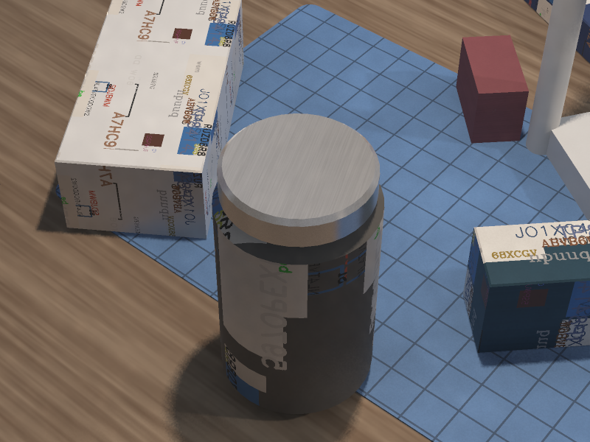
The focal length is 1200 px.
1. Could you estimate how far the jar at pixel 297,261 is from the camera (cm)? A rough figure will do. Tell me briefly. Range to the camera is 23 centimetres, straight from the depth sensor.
The jar at pixel 297,261 has a depth from the camera of 23 centimetres.
